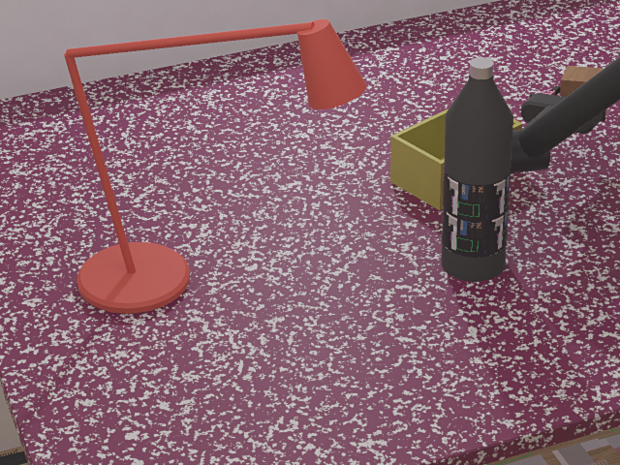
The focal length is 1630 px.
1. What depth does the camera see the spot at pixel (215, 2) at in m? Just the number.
2.7
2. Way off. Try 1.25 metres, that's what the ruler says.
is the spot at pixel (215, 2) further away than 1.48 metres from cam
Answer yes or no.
No.
